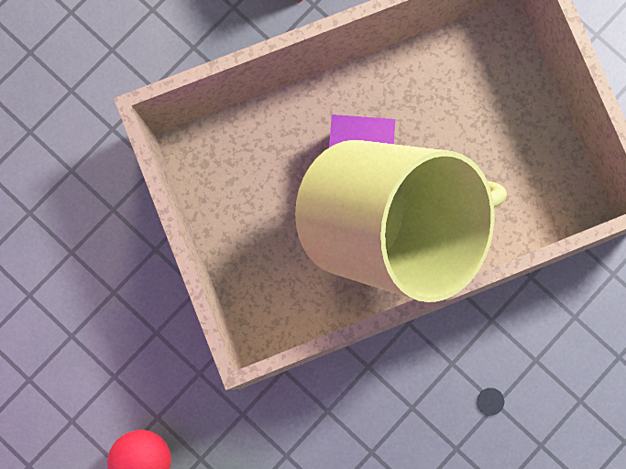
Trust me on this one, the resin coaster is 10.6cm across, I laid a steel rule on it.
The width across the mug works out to 8.5cm.
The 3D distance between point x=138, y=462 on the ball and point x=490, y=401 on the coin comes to 24.1cm.
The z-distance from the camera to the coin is 64.2cm.
